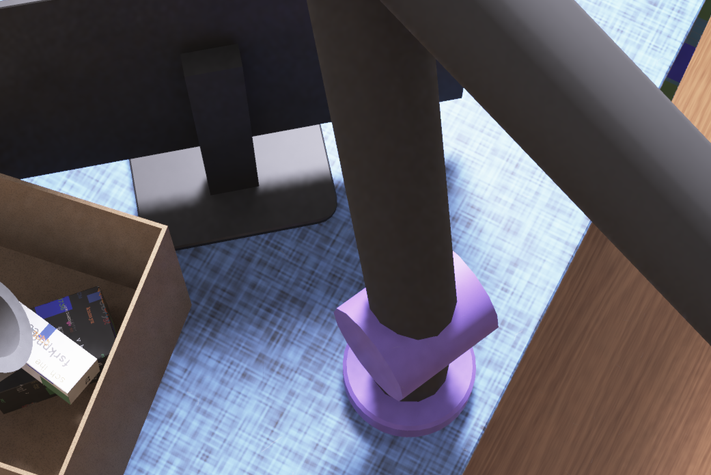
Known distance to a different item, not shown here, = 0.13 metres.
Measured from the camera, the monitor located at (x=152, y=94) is 1.4 metres away.
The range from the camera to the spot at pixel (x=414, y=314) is 1.2 metres.
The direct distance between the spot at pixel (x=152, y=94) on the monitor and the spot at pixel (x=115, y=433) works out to 0.3 metres.
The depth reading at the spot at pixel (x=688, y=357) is 2.3 metres.
